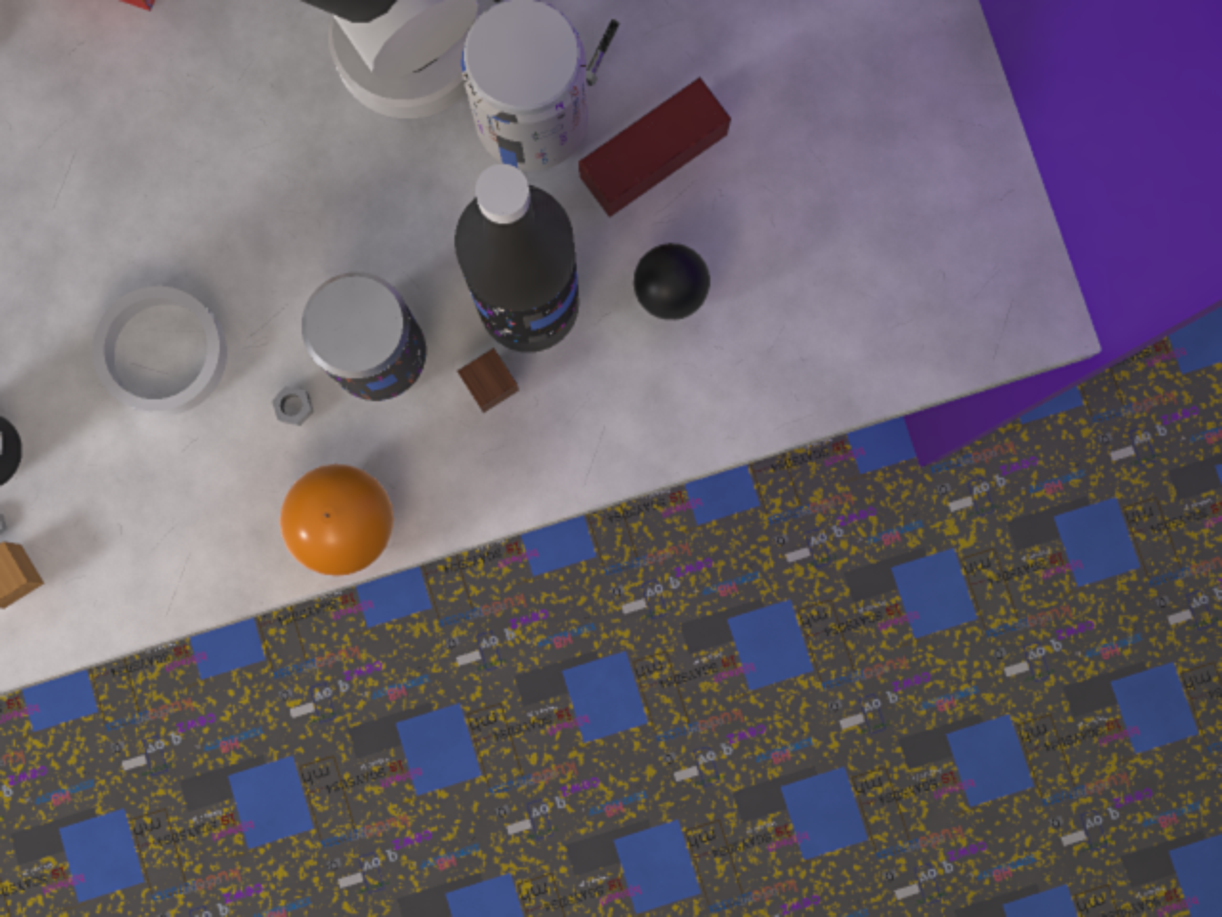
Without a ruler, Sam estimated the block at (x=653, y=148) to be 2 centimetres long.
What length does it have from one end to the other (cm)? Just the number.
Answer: 11.5
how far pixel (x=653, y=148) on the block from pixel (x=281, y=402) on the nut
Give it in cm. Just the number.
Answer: 33.2
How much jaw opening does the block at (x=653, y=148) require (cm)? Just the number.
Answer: 4.6
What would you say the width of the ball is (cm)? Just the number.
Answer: 5.4
